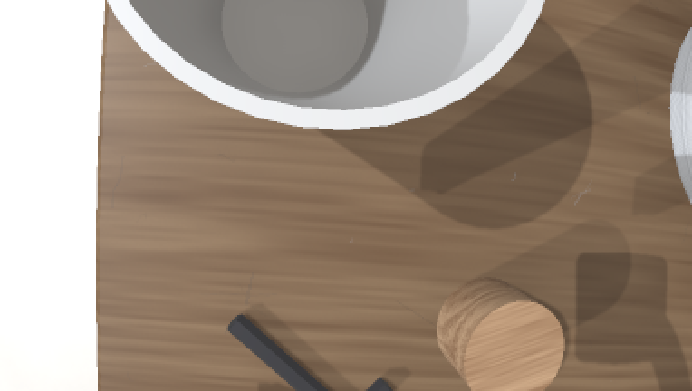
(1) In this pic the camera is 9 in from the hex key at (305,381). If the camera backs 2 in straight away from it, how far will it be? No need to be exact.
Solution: 11 in.
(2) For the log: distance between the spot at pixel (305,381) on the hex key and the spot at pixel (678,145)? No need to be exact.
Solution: 8 in.
